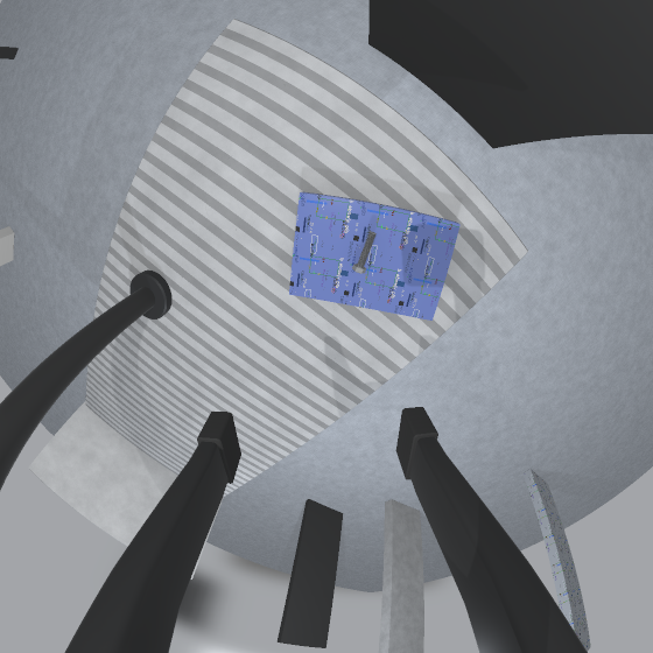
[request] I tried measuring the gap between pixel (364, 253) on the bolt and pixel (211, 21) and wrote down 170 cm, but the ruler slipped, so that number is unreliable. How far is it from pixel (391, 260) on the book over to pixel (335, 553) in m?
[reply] Approx. 2.196 m
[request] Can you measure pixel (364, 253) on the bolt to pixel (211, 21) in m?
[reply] Approx. 1.256 m
